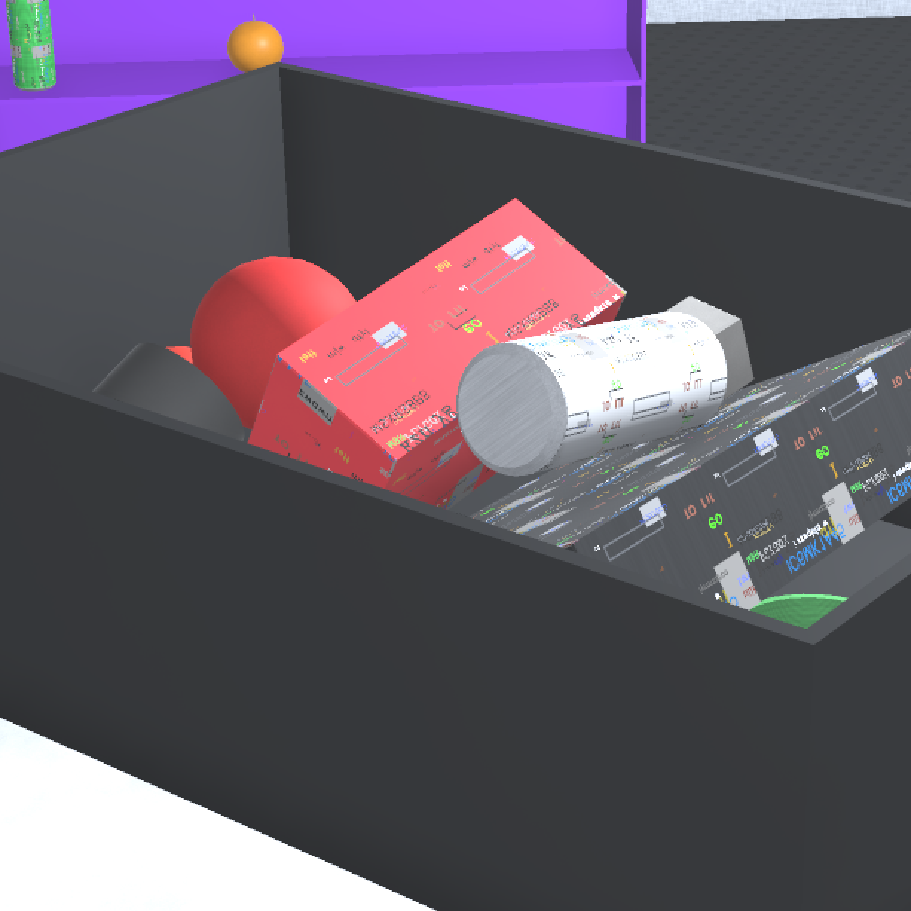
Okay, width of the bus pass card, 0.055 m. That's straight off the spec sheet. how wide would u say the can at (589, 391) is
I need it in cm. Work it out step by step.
Distance ≈ 100.6 cm
Opposite edges: (576, 328), (607, 452)
Size in the image = √((607 − 576)² + (452 − 328)²) = 128 px
Focal length ≈ 2490 px
True size = distance × size in the image / focal length = 100.6 × 128 / 2490 = 5.2 cm
